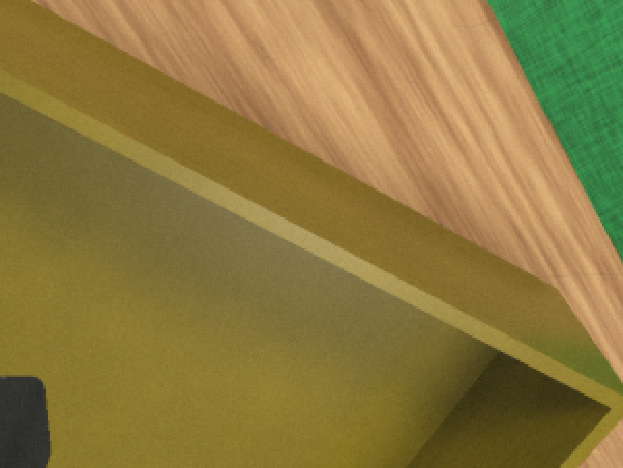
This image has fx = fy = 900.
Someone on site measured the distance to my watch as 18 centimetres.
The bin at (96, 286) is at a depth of 24.7 centimetres.
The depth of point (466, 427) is 26.3 centimetres.
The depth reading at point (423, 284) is 20 centimetres.
